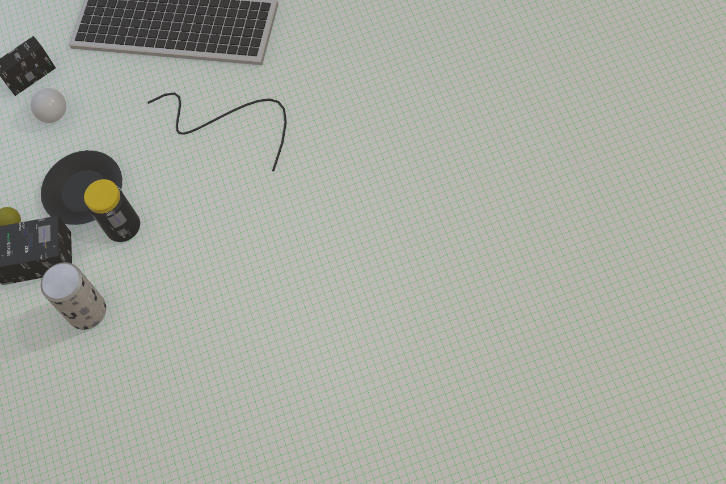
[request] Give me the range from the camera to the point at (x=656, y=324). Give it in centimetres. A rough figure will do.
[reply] 188 cm
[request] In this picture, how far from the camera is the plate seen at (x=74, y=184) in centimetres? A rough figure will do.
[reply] 212 cm
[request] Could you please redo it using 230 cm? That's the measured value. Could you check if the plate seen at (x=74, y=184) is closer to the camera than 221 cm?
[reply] no
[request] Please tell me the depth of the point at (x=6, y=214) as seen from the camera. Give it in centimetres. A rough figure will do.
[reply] 224 cm
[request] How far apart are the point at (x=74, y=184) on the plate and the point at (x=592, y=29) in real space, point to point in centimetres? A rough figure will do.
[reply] 99 cm
